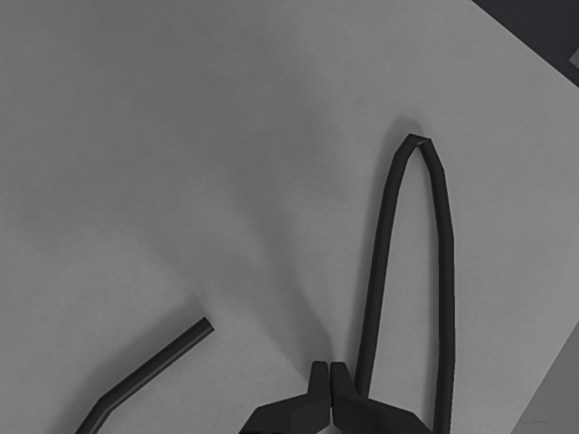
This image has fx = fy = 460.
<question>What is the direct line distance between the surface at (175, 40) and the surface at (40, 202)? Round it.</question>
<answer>about 8 centimeters</answer>
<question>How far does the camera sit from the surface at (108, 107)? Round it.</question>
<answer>about 17 centimeters</answer>
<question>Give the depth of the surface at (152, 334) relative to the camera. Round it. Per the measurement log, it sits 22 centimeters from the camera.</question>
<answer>22 centimeters</answer>
